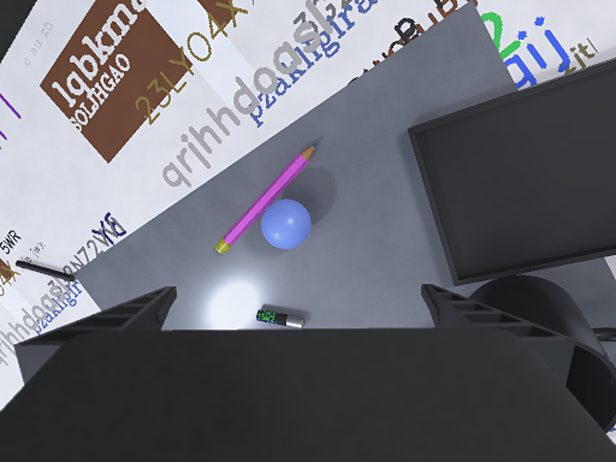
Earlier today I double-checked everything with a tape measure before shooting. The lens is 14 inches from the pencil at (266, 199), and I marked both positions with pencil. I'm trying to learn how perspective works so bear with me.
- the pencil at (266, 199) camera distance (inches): 14
